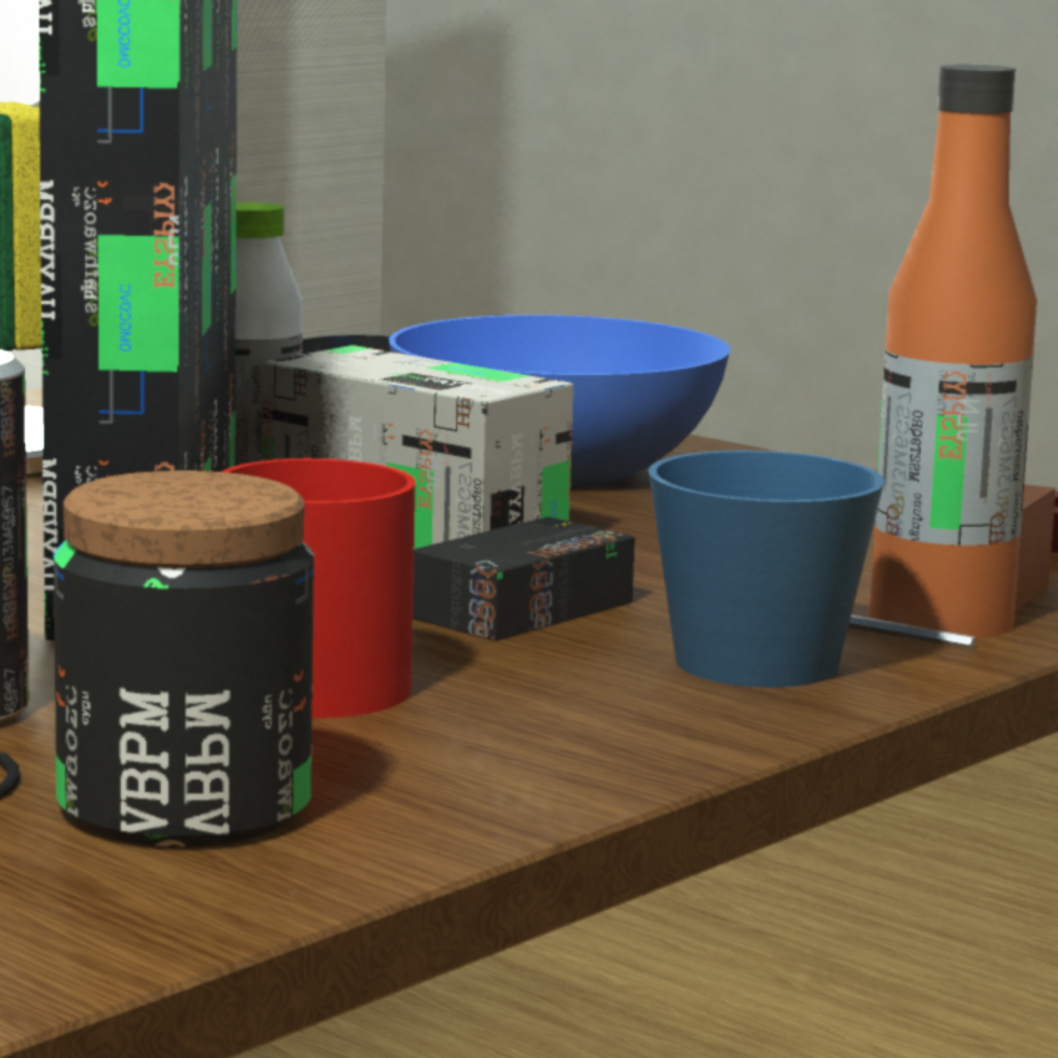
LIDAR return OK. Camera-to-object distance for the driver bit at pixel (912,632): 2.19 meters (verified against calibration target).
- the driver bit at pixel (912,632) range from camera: 2.19 meters
